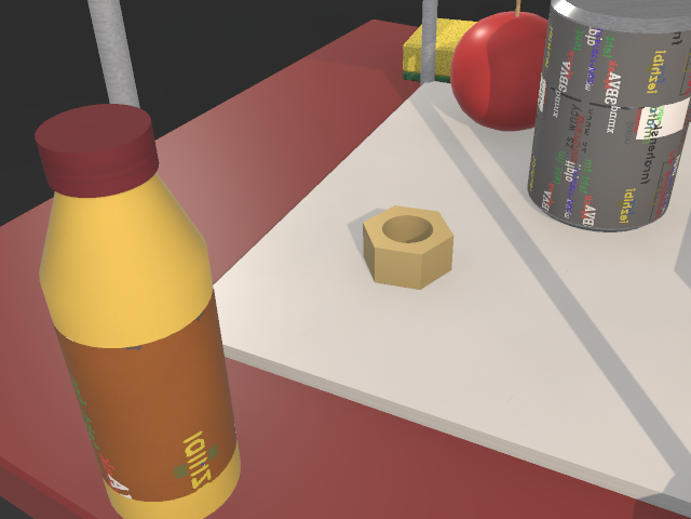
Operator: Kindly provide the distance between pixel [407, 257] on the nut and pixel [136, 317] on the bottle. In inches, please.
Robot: 6.5 inches.
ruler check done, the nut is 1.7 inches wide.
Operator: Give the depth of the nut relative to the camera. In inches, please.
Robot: 14 inches.
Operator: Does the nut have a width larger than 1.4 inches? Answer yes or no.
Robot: Yes.
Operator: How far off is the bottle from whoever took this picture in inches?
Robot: 8.4 inches.
